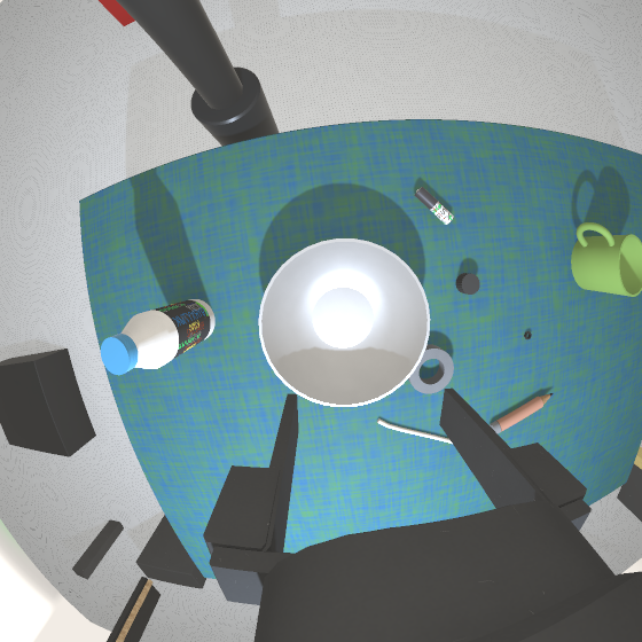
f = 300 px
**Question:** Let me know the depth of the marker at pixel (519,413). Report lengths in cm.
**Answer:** 34.7

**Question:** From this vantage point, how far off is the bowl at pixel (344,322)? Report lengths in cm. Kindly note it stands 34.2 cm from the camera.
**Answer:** 34.2

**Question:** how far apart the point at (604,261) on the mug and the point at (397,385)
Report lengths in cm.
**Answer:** 31

